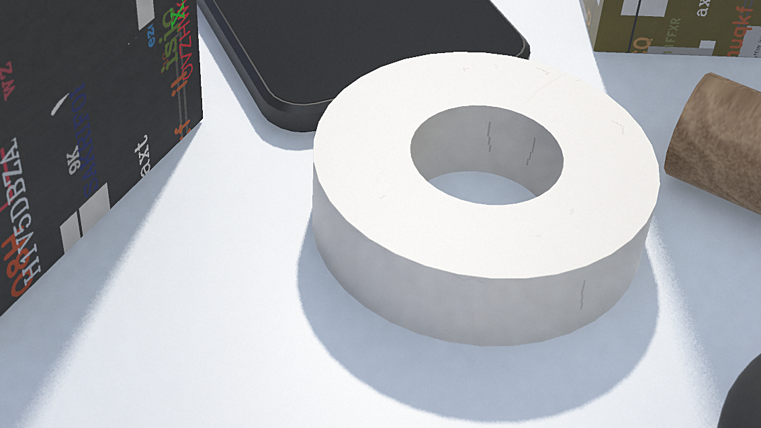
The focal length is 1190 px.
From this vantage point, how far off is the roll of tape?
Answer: 224 millimeters.
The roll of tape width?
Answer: 68 millimeters.
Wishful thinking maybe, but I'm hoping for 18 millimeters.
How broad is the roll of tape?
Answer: 68 millimeters.
